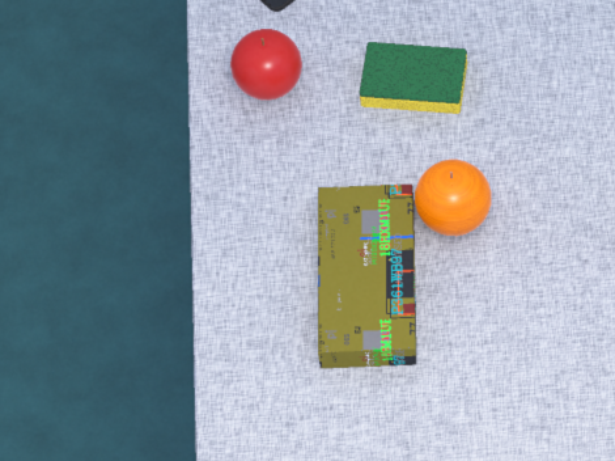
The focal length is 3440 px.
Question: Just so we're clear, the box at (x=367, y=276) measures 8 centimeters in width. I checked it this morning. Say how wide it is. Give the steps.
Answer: Actual span = 8.0 cm (given)
No estimate is needed, so the answer is 8.0 cm.
